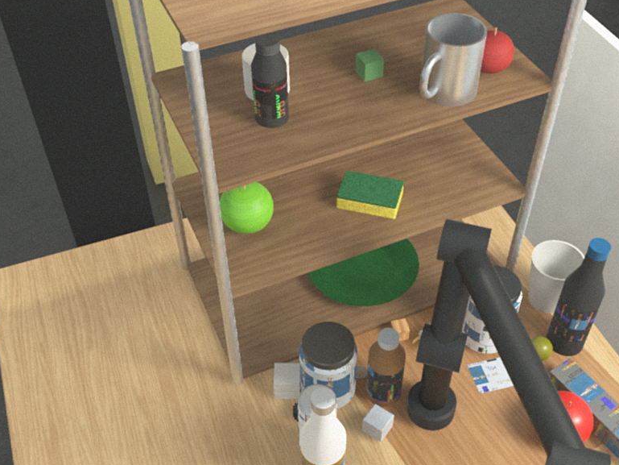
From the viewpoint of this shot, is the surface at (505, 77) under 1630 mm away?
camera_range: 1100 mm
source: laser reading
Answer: yes
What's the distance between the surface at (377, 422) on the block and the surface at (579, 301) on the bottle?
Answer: 348 mm
